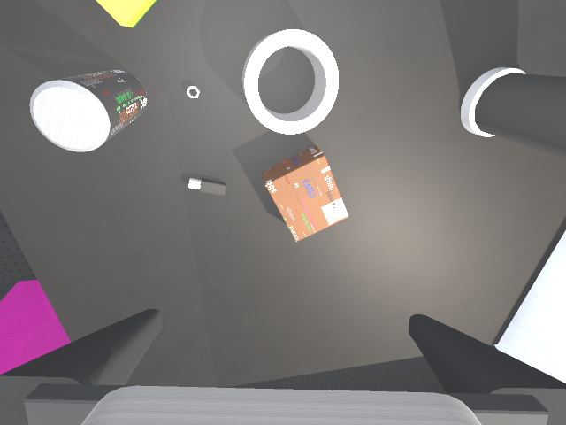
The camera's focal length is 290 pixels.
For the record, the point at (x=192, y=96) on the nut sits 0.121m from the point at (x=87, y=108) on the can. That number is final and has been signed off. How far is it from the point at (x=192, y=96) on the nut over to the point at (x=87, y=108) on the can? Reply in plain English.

0.121m

